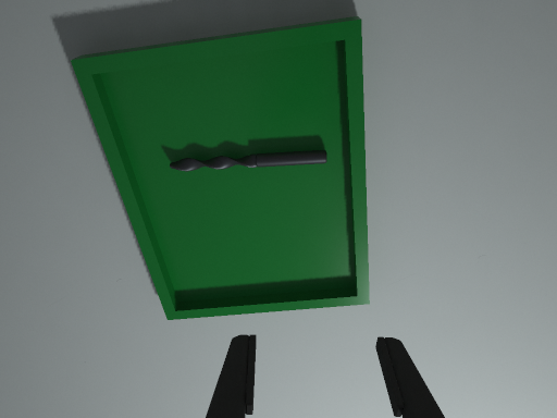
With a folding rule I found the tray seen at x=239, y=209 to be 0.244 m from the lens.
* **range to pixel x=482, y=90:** 0.209 m.
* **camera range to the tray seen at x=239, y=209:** 0.244 m.
